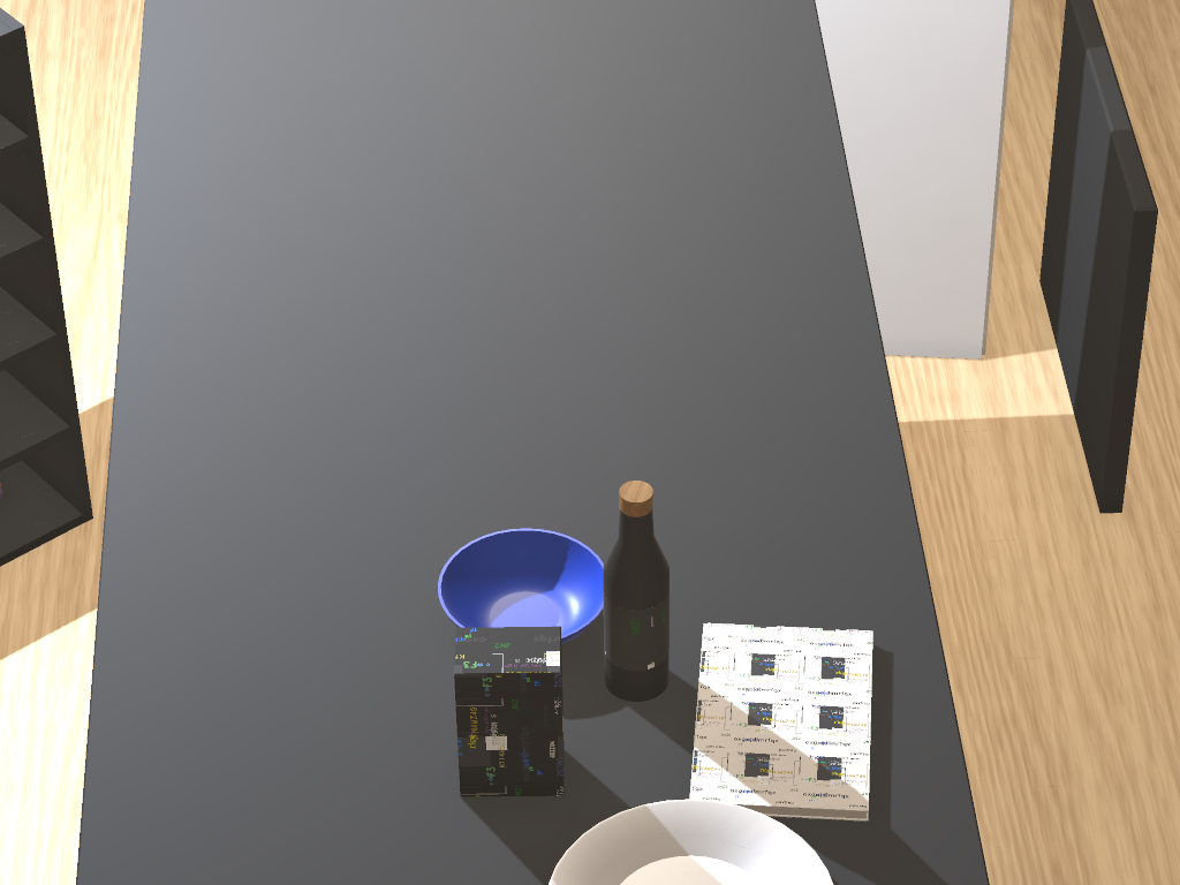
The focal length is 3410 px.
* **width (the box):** 0.09 m
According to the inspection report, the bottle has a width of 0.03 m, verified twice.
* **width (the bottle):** 0.03 m
